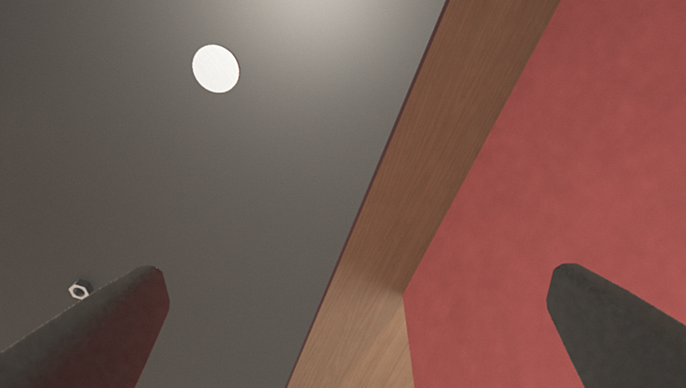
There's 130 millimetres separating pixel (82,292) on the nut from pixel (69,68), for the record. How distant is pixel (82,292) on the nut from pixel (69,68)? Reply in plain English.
You said it's 130 millimetres.
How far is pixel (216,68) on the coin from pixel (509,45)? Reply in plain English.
It comes to 868 millimetres.
